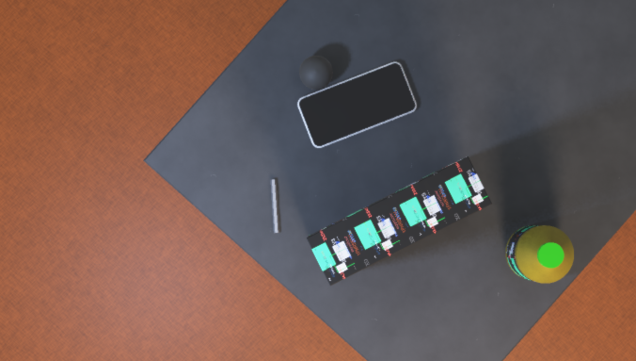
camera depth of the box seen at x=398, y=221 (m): 1.72
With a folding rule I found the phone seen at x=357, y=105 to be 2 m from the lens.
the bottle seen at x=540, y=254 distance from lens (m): 1.84
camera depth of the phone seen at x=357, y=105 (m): 2
